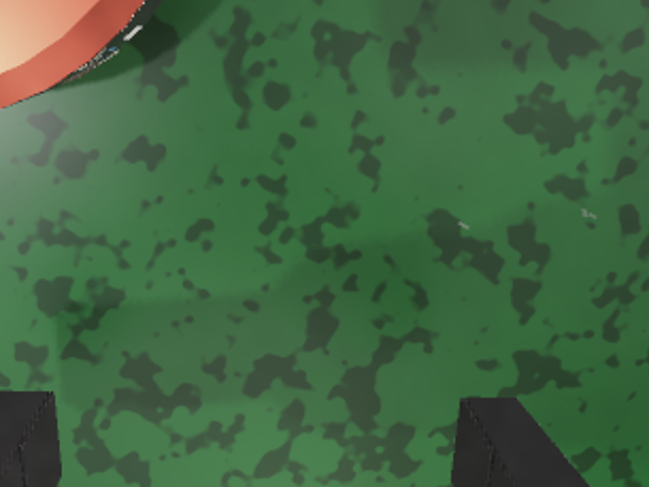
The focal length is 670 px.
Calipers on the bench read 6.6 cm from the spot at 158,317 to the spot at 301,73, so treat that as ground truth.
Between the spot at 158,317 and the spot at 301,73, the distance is 6.6 cm.
